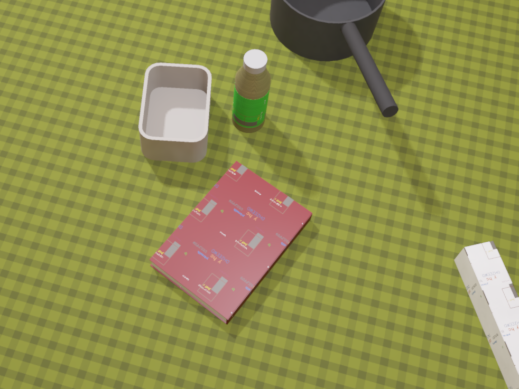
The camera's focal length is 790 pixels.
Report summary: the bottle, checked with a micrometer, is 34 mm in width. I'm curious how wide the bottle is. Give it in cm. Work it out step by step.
Actual size: about 3.4 cm (given)
Answer: 3.4 cm
